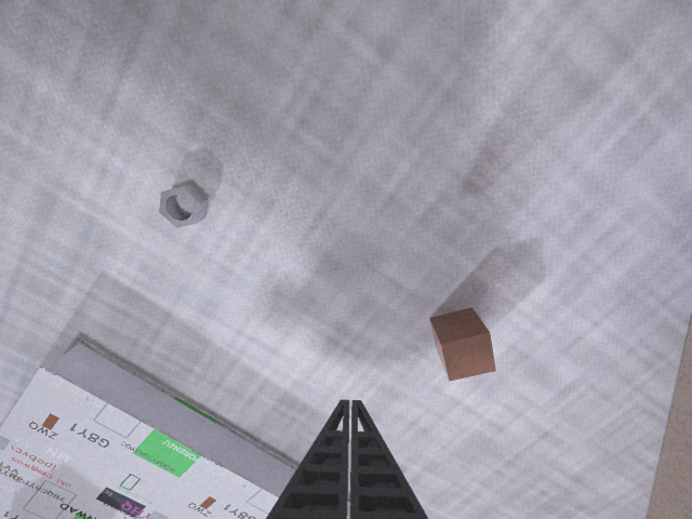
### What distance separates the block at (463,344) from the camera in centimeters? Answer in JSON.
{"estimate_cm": 11.4}

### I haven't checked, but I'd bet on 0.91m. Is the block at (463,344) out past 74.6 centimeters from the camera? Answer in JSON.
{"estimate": false}

